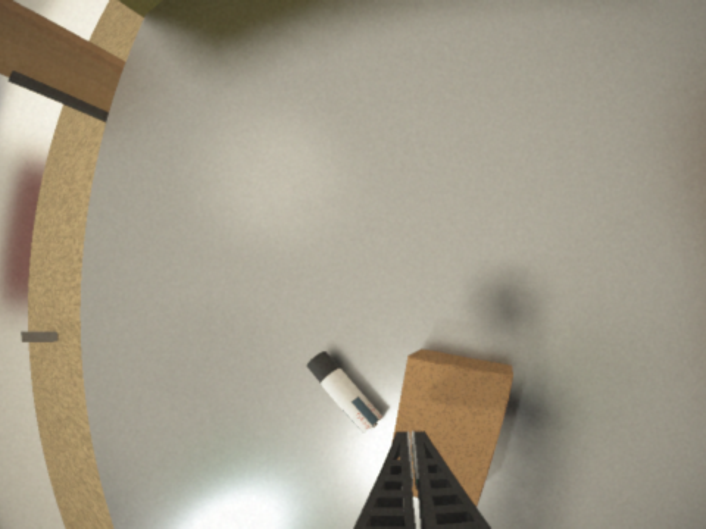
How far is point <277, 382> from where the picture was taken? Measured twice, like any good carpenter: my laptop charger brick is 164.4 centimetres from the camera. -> approximately 21.4 centimetres
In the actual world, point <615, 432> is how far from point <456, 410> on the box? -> approximately 9.1 centimetres
